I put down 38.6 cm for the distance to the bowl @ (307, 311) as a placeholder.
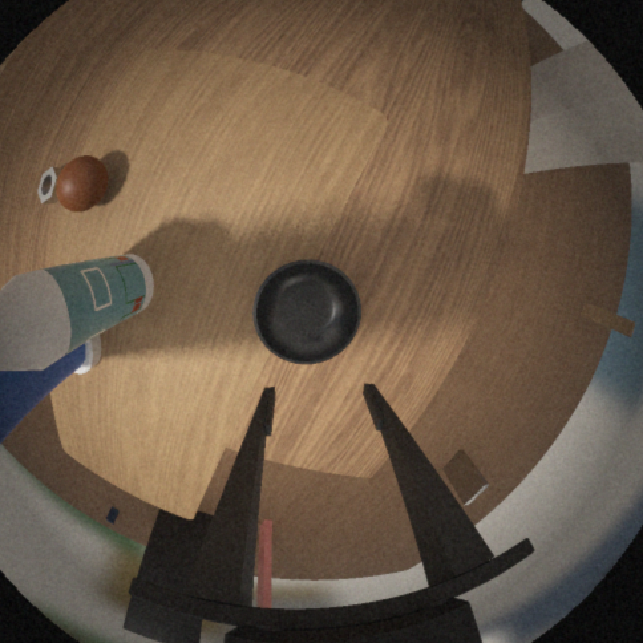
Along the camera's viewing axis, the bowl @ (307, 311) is 21.8 cm out.
